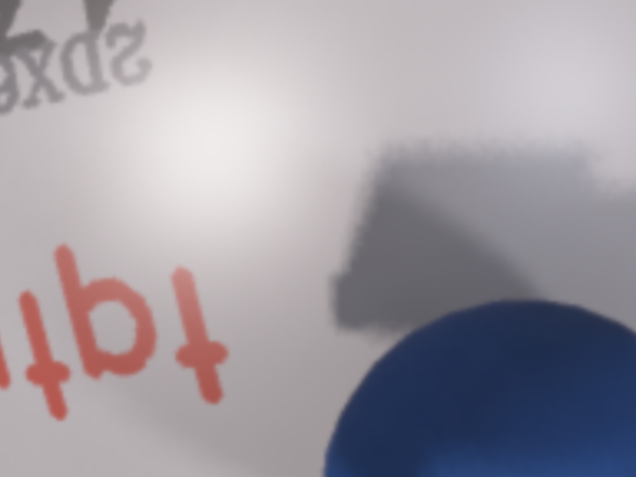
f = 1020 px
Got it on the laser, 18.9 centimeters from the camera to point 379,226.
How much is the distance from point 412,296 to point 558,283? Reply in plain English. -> Straight line: 2.7 centimeters.
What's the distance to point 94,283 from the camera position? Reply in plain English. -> 20.6 centimeters from the camera.
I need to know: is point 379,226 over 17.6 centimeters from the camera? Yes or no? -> Yes.
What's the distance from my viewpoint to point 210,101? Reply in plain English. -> It's 19.2 centimeters away.
